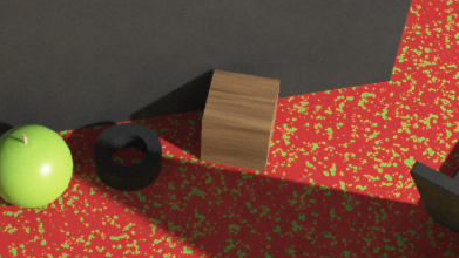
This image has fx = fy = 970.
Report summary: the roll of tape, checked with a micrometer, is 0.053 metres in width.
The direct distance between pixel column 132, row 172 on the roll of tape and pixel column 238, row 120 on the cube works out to 0.093 metres.
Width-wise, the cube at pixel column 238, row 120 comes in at 0.054 metres.
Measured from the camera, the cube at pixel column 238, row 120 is 0.748 metres away.
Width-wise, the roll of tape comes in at 0.053 metres.
